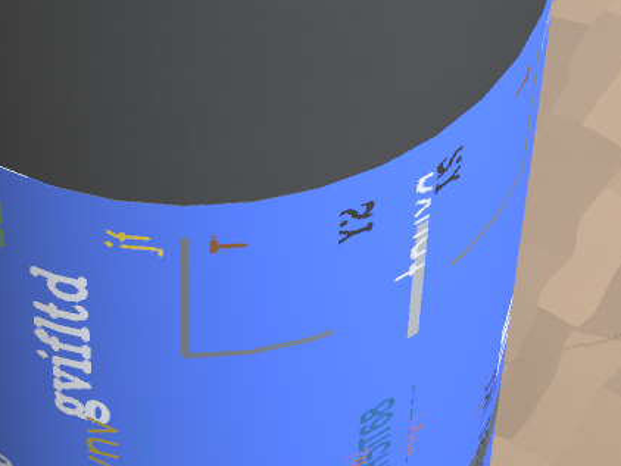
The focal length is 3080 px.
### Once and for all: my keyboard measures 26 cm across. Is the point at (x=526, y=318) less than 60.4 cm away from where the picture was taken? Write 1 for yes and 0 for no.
1

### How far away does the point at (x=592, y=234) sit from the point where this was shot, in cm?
53.4

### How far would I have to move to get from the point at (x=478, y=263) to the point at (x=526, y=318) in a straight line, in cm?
14.3

